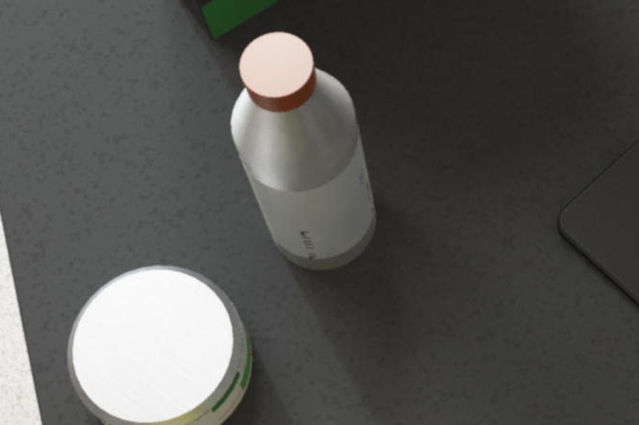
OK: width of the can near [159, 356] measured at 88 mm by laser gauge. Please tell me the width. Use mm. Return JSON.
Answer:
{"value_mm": 88}
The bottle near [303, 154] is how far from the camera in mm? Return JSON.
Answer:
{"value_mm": 565}
